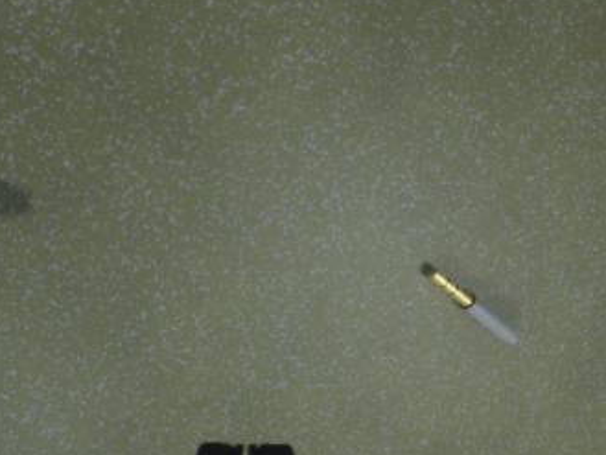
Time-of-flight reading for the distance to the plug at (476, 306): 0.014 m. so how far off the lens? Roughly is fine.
That 0.014 m doesn't fit this picture. I'd estimate 0.27 m.
